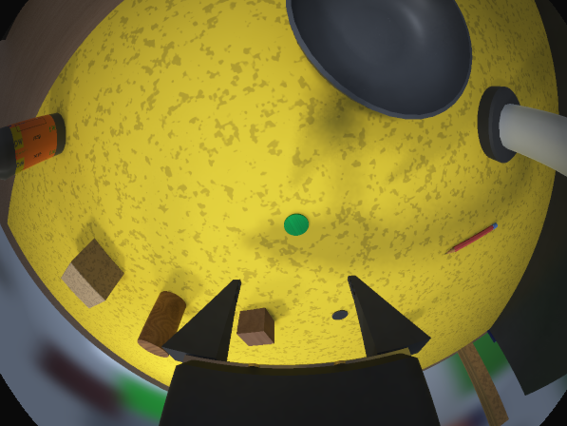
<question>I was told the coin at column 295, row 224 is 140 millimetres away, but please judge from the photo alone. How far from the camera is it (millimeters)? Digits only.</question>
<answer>186</answer>
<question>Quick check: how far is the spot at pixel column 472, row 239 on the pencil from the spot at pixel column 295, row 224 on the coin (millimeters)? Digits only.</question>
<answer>249</answer>
